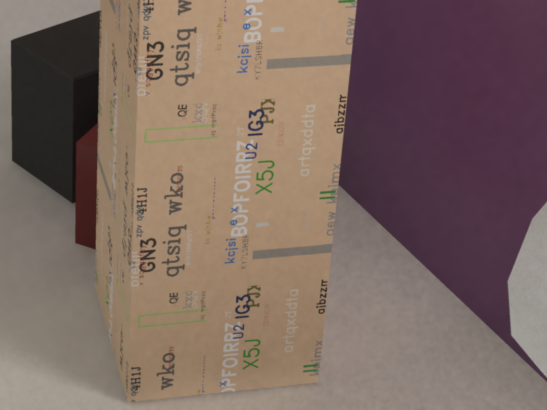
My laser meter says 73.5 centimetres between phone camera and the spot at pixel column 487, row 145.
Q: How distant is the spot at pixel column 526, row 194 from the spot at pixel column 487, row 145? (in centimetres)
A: 2.9 centimetres
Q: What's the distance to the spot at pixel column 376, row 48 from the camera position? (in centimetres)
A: 79.3 centimetres
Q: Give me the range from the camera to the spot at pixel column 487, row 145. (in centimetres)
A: 73.5 centimetres
